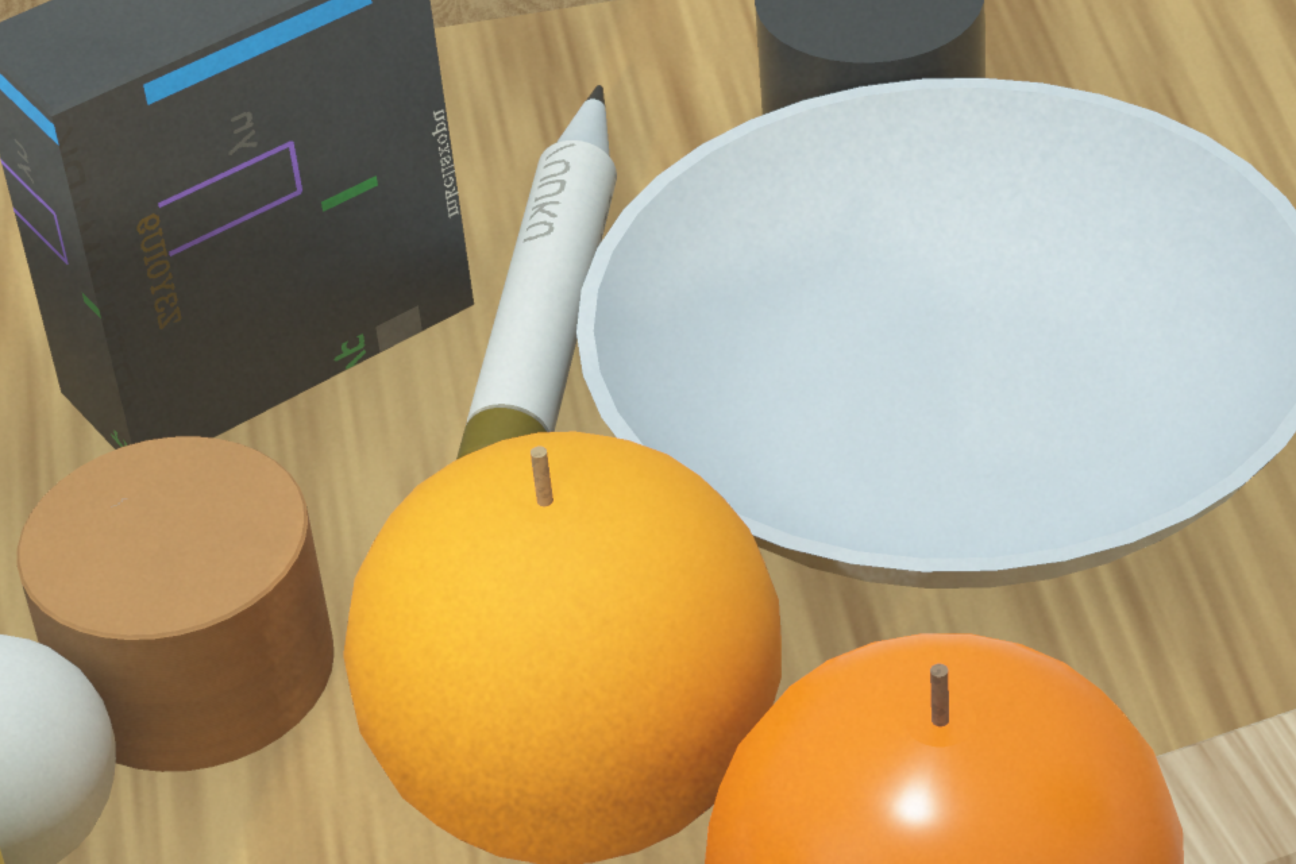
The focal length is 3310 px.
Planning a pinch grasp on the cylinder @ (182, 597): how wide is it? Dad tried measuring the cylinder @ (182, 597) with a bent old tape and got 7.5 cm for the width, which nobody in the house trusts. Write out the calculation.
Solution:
Depth ≈ 54.3 cm
Opposite edges: (38, 639), (319, 568)
Size in pixels = √((319 - 38)² + (639 - 568)²) = 290 px
Real size = depth × size in pixels / focal length = 54.3 × 290 / 3310 = 4.8 cm
